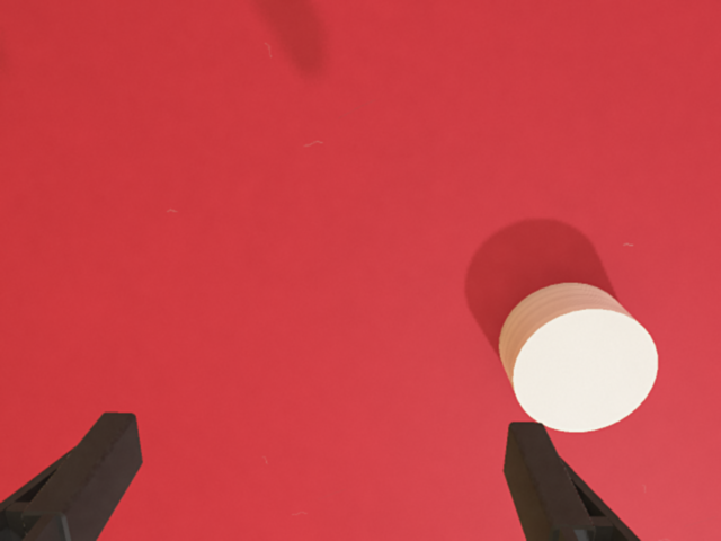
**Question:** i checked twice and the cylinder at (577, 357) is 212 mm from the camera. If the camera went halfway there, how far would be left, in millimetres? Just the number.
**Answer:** 106

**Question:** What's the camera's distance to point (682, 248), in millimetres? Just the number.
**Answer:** 222

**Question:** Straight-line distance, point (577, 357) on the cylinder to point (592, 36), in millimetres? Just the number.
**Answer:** 120

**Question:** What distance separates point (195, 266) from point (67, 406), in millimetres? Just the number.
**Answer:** 101

